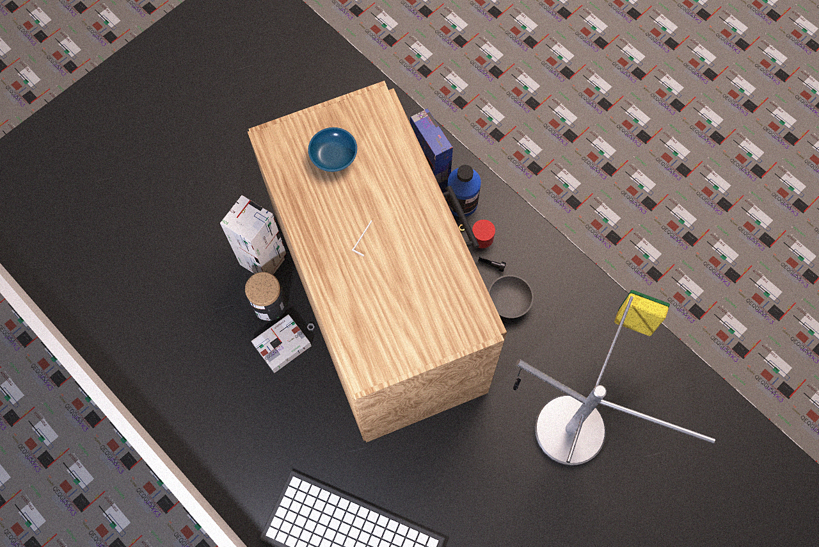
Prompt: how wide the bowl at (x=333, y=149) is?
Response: 0.08 m.

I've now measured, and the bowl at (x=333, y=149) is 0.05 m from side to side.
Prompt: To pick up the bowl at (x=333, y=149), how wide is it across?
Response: 0.05 m.

